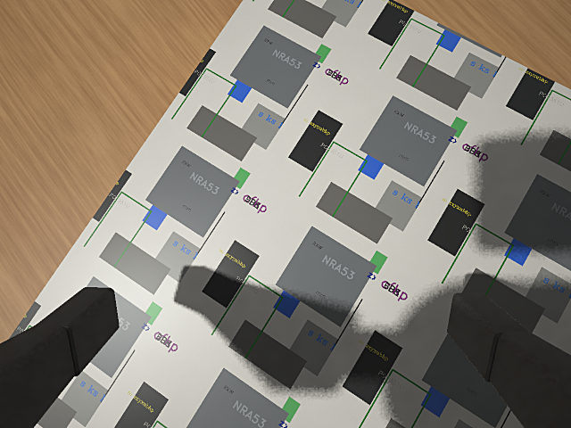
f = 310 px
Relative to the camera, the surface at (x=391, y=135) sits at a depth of 12 centimetres.
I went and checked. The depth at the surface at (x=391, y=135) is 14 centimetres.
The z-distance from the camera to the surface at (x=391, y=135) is 14 centimetres.
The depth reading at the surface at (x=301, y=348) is 13 centimetres.
